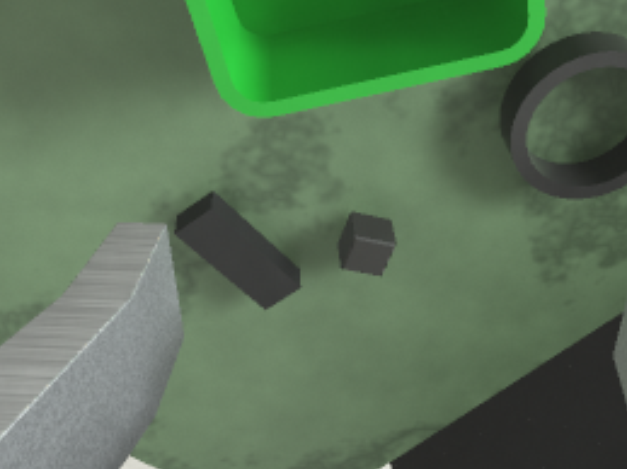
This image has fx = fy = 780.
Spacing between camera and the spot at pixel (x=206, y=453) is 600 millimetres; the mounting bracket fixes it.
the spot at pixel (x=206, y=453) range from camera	600 millimetres
